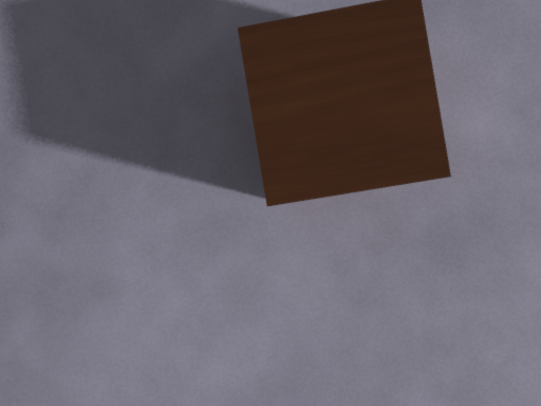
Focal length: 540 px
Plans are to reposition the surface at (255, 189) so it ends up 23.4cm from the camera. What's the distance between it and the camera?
About 18.1cm.
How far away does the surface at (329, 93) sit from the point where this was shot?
About 13.3cm.
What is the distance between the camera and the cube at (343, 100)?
About 13.3cm.
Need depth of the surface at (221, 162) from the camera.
About 18.1cm.
